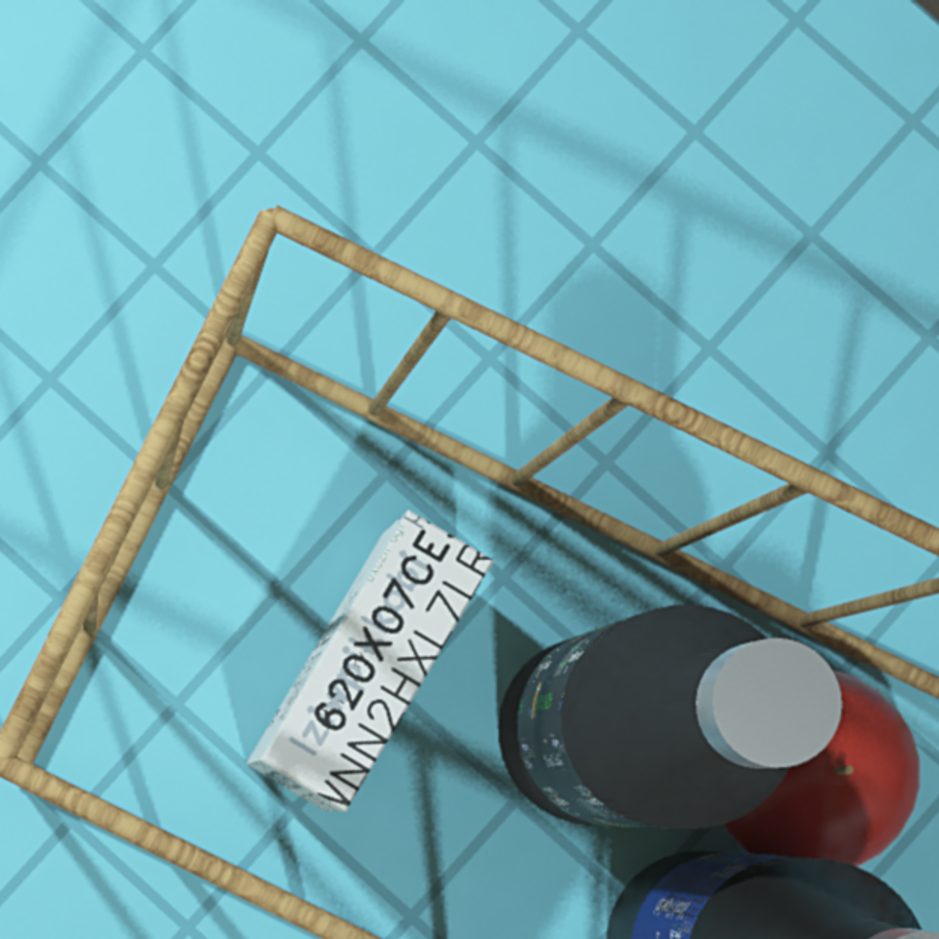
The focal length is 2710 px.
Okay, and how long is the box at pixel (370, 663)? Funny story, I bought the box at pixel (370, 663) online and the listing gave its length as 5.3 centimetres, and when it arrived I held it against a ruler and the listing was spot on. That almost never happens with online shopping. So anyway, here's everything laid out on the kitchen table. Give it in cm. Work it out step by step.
Actual size ≈ 5.3 cm (given)
Answer: 5.3 cm
